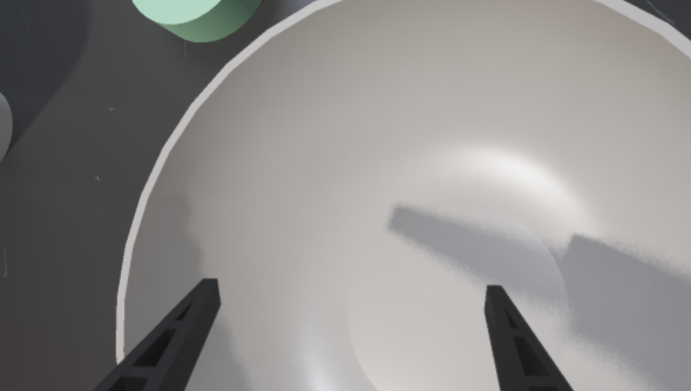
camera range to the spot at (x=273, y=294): 217 mm
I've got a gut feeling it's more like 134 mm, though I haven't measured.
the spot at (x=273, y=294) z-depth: 217 mm
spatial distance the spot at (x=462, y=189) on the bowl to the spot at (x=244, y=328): 94 mm
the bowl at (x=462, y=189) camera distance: 202 mm
